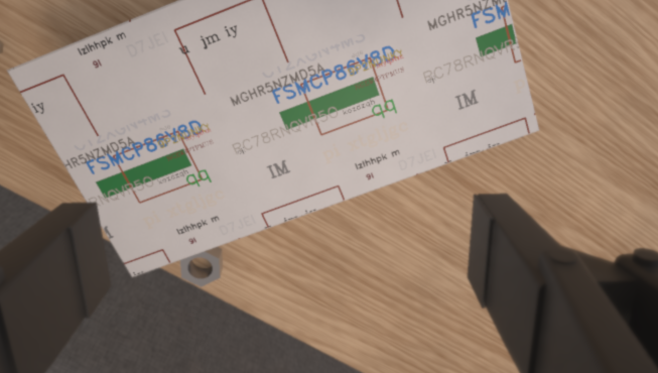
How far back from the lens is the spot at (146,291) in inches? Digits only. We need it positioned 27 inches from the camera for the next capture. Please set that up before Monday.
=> 35.7
